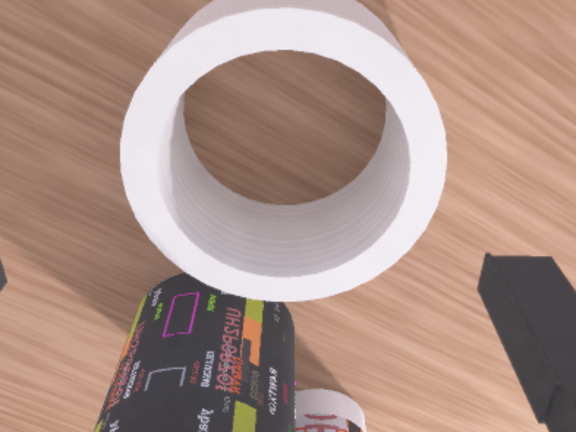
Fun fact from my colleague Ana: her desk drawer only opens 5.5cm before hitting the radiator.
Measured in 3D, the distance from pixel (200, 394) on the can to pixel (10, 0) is 14.7cm.
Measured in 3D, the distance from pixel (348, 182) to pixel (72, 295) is 13.6cm.
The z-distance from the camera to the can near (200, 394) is 17.8cm.
